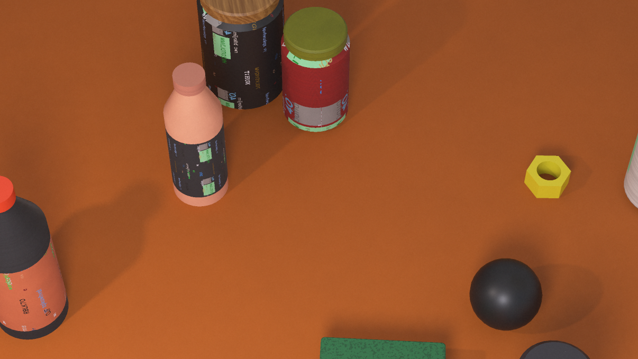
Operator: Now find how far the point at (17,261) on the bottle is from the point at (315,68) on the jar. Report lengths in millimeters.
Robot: 353 millimetres.
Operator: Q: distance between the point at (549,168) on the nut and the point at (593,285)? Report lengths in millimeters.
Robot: 138 millimetres.
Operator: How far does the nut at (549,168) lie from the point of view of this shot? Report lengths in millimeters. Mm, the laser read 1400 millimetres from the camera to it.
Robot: 1400 millimetres.
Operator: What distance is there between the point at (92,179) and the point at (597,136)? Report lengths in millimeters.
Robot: 531 millimetres.
